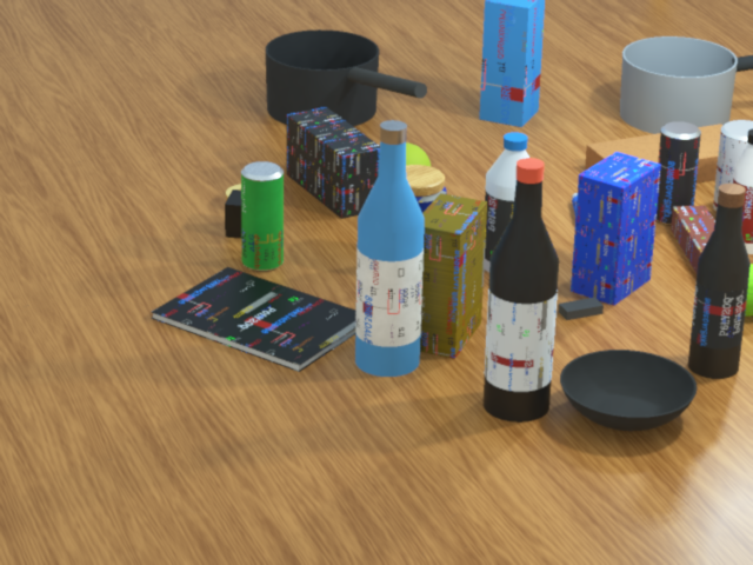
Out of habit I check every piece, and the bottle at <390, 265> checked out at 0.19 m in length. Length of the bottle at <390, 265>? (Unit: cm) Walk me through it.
True span ≈ 19.0 cm (from the question)
Answer: 19.0 cm
